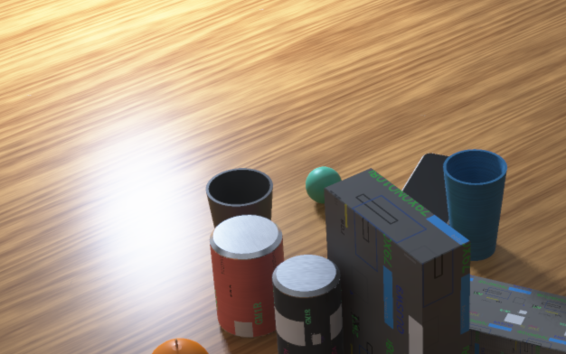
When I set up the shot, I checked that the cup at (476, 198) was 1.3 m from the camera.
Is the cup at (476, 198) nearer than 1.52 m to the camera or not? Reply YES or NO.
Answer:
YES
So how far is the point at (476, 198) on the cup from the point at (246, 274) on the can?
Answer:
0.2 m
